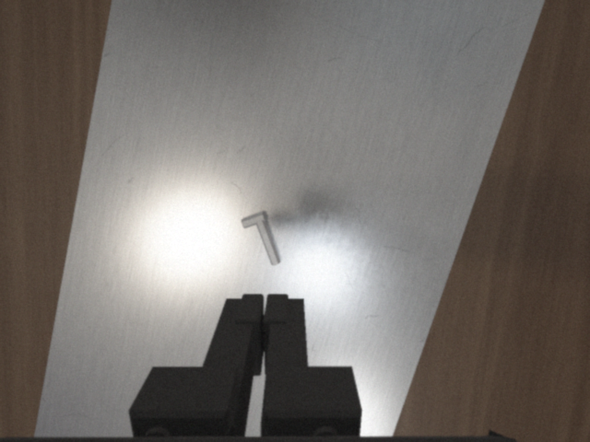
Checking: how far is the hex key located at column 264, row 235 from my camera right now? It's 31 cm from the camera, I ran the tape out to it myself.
31 cm
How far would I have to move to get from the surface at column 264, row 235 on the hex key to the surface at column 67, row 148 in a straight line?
19.3 cm
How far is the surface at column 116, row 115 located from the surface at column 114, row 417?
29.5 cm
